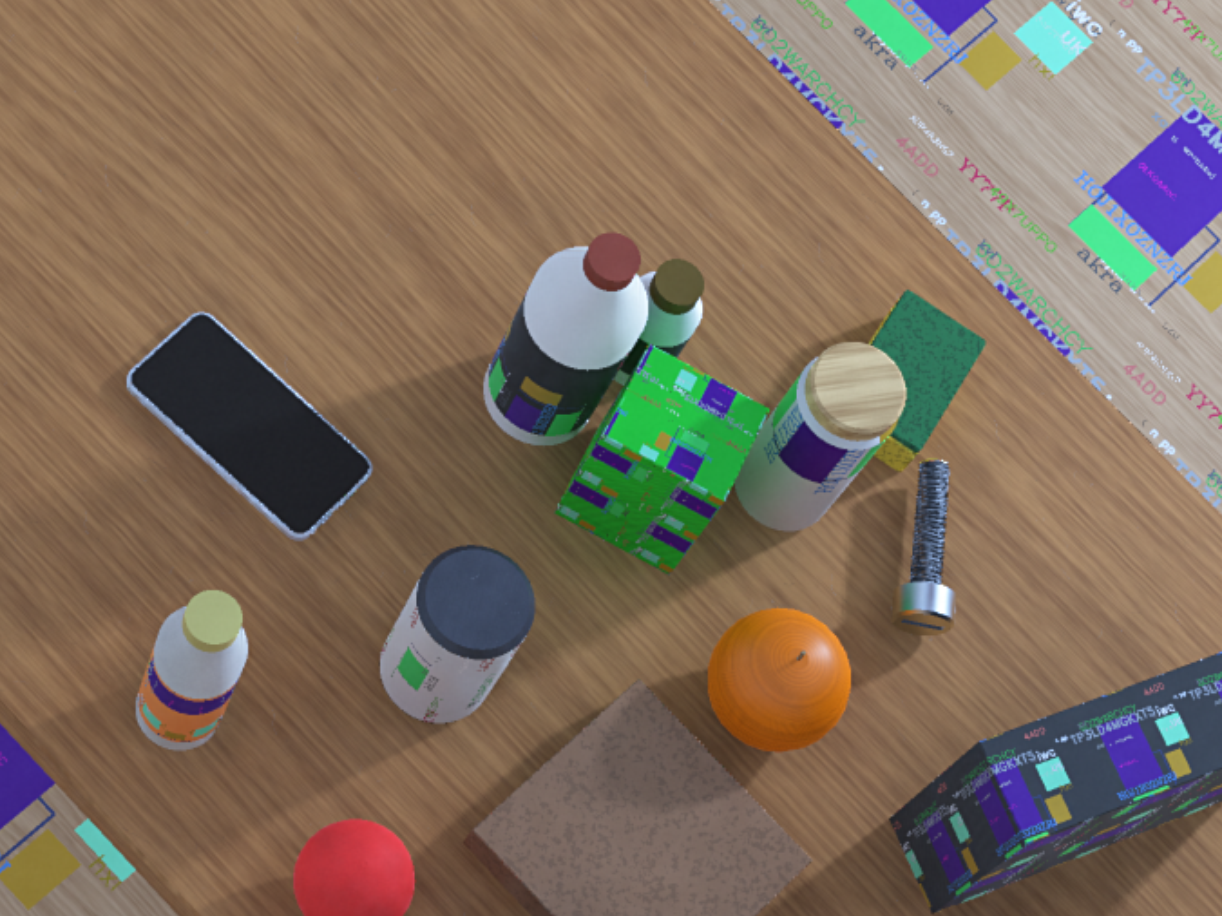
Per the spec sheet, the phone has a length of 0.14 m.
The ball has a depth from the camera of 1.64 m.
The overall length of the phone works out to 0.14 m.
